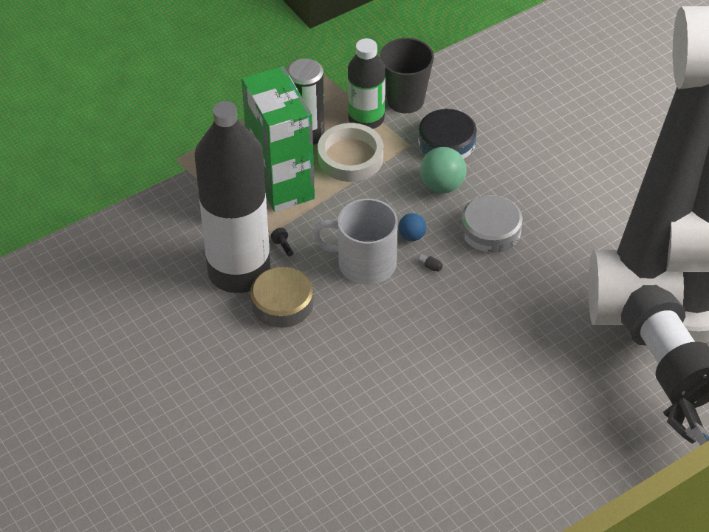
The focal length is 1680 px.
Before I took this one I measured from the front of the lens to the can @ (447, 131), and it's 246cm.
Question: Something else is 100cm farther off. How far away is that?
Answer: 346cm

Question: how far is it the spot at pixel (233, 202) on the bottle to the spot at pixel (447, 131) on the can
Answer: approx. 43cm

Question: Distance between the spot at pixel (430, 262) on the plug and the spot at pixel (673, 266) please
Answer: approx. 35cm

